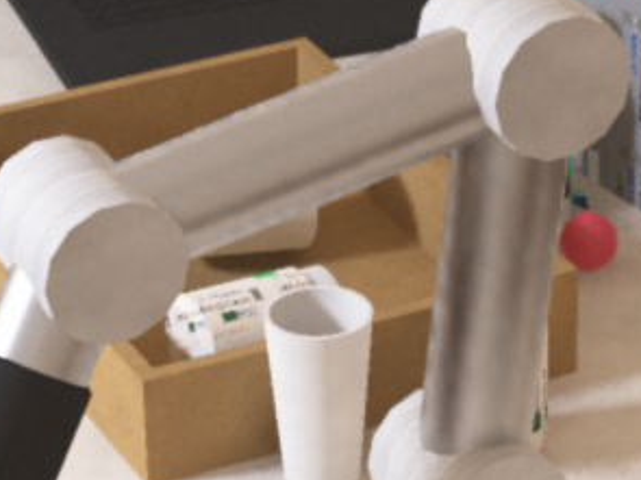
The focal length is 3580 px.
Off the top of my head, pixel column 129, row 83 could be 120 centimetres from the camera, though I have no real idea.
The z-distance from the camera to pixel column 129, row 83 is 253 centimetres.
